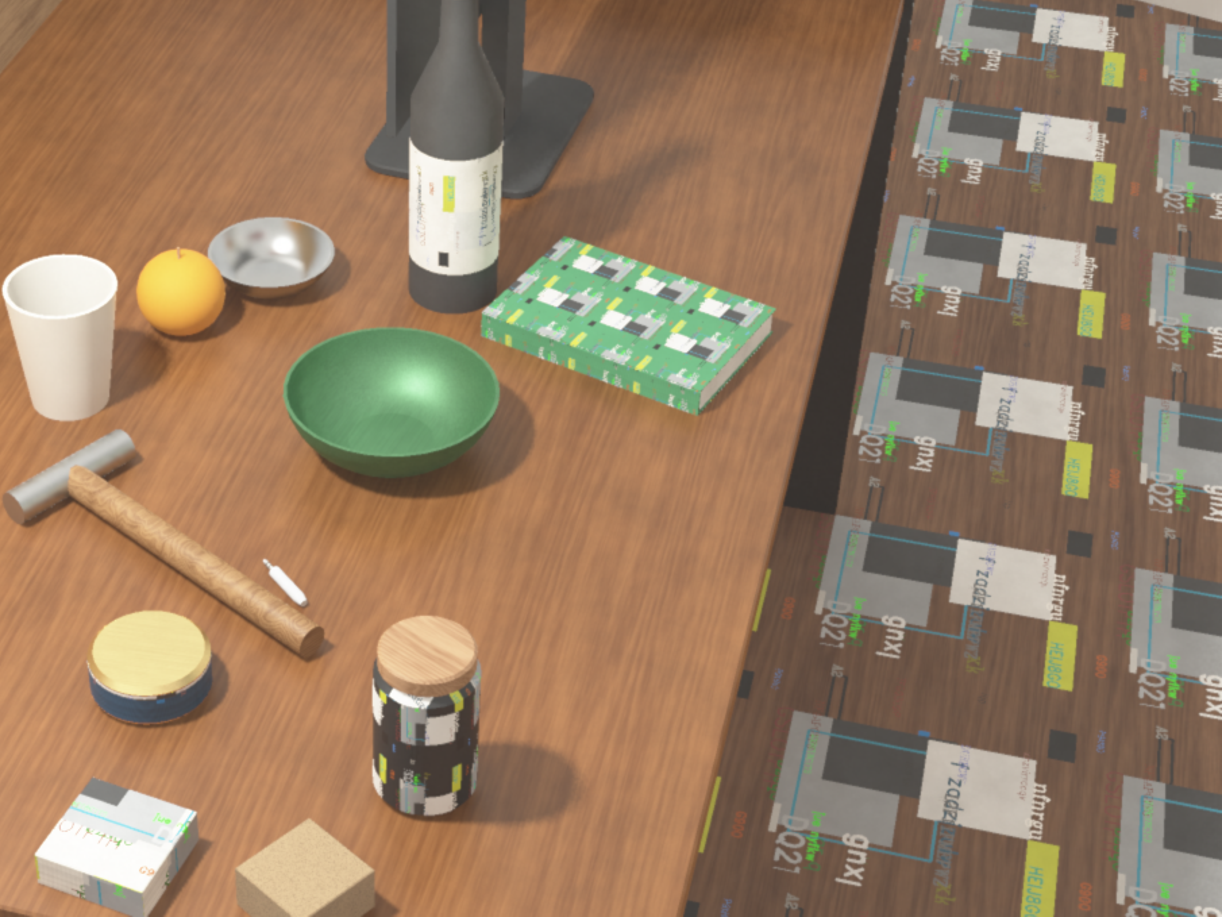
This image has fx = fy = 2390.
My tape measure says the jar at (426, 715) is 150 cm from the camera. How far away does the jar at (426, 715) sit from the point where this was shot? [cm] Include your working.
Distance from the camera = 150.0 cm (your figure)
Answer: 150.0 cm
